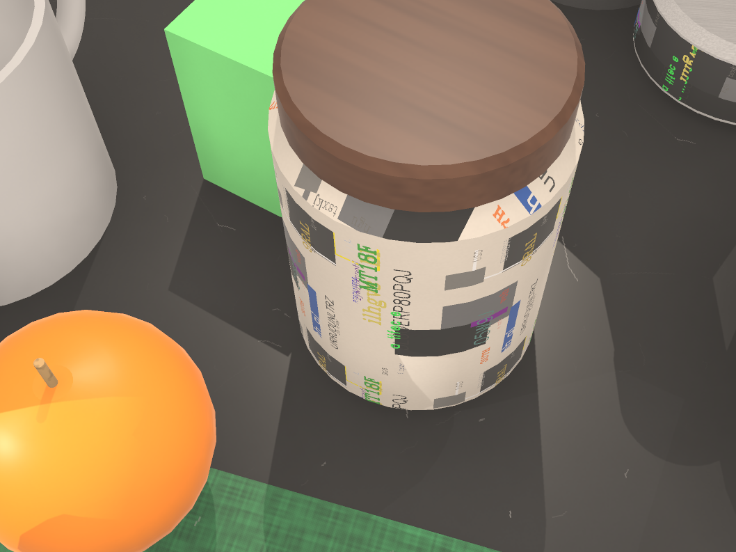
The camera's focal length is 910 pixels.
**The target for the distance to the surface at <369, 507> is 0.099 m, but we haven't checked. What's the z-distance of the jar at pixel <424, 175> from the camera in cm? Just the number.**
18.5

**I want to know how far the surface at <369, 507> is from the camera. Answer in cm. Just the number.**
25.9

